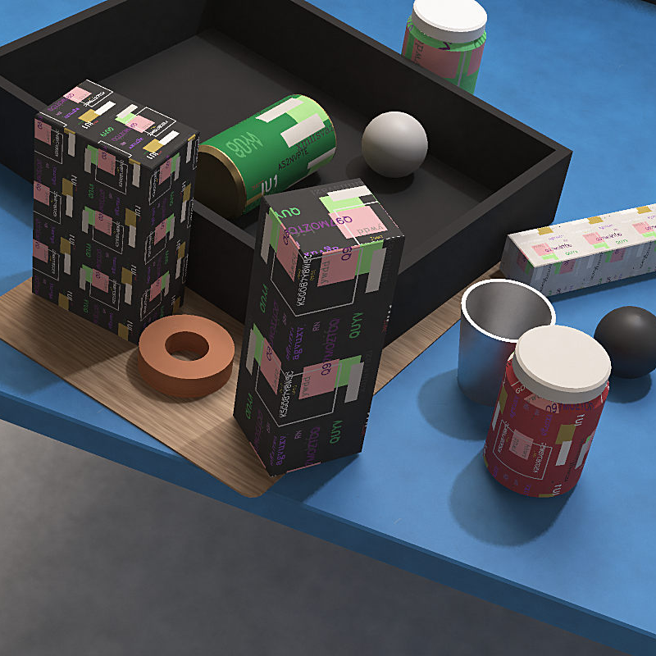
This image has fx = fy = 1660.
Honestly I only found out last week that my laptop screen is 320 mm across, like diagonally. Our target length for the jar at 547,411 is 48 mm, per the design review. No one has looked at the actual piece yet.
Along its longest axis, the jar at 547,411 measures 123 mm.
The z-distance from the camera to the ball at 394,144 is 1395 mm.
